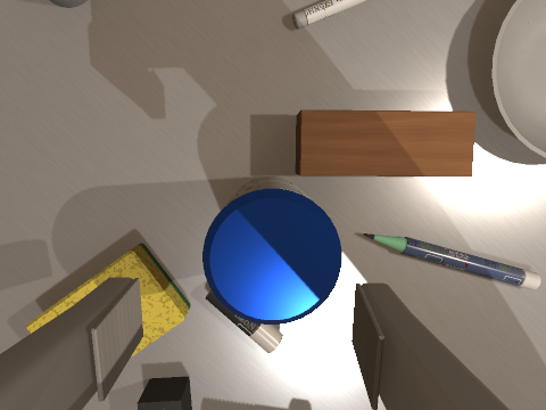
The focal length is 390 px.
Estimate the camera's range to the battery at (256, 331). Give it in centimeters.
29.4 centimeters

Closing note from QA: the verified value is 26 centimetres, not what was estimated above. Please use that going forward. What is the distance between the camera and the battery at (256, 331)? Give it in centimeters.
26 centimeters

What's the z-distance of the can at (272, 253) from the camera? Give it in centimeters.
16 centimeters

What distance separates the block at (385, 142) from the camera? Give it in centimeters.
22.7 centimeters

